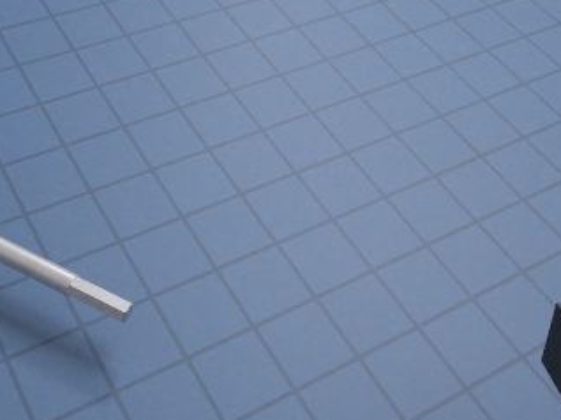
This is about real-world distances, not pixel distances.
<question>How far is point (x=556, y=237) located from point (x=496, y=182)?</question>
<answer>About 15 millimetres</answer>
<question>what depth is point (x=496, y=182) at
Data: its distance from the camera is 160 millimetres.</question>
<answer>160 millimetres</answer>
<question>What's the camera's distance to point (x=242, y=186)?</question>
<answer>About 149 millimetres</answer>
